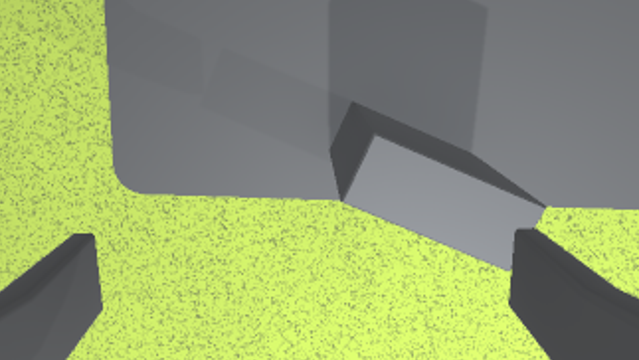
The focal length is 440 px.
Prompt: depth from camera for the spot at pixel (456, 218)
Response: 17 centimeters

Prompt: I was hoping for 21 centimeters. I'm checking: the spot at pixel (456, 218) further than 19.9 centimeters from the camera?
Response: No

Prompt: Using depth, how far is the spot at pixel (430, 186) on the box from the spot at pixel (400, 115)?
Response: 7.7 centimeters

